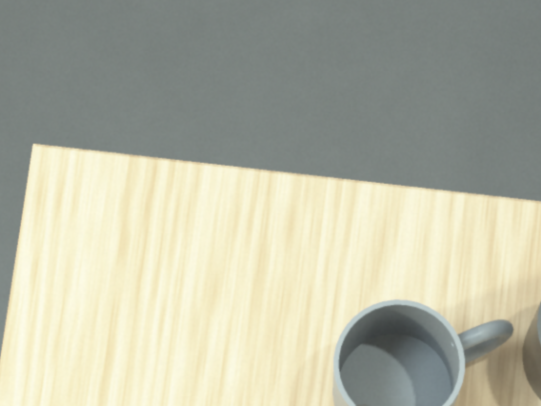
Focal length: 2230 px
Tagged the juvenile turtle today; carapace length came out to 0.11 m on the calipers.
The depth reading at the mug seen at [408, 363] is 1.34 m.
